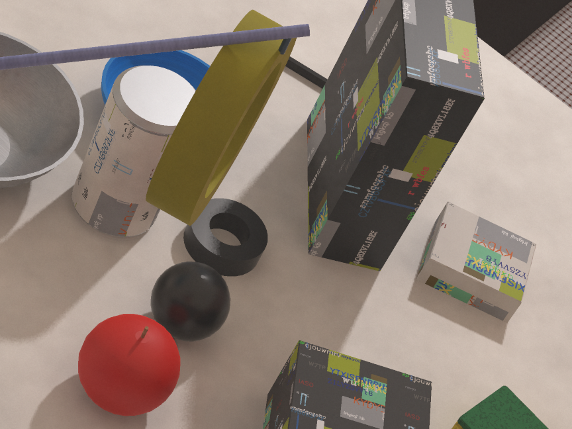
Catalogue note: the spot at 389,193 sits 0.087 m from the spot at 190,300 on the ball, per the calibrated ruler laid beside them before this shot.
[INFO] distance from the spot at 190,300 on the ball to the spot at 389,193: 0.087 m
